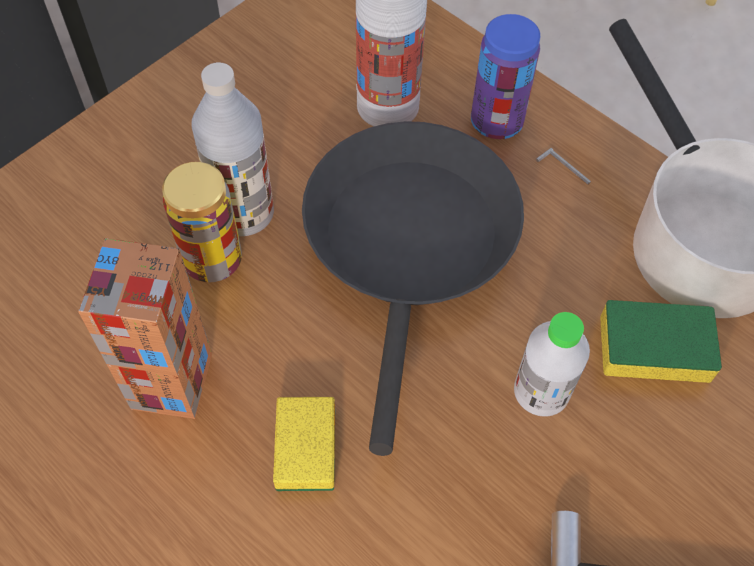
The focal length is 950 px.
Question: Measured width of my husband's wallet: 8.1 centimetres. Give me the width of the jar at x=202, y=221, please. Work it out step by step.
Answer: Distance ≈ 94.3 cm
Edges: (171, 229), (233, 214)
Apparent size = sqrt((233 - 171)^2 + (229 - 214)^2) = 64 px
True size = distance * apparent size / focal length = 94.3 * 64 / 950 = 6.4 cm
